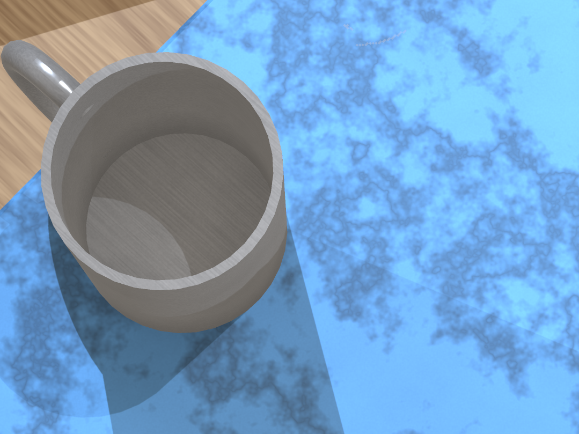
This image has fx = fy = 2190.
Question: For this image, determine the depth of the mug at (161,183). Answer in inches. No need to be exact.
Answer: 30

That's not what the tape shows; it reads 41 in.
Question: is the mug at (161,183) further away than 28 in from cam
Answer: yes

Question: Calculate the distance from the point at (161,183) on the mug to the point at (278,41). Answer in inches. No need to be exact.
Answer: 4

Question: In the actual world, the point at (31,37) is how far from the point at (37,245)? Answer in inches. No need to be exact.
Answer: 54

